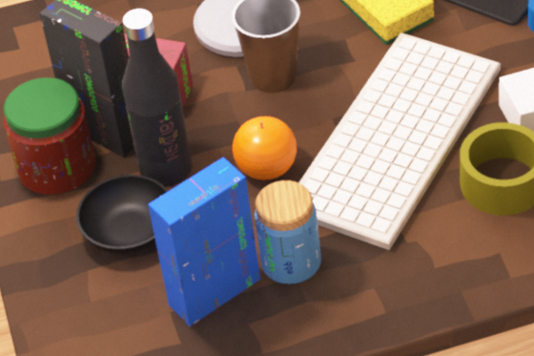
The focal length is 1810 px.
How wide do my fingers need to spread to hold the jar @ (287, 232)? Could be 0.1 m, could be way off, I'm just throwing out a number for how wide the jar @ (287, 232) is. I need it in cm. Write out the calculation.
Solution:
Distance: about 188.6 cm
Edges: (257, 235), (317, 228)
Size in pixels = sqrt((317 - 257)^2 + (235 - 228)^2) = 60 px
True size = distance * size in pixels / focal length = 188.6 * 60 / 1810 = 6.3 cm
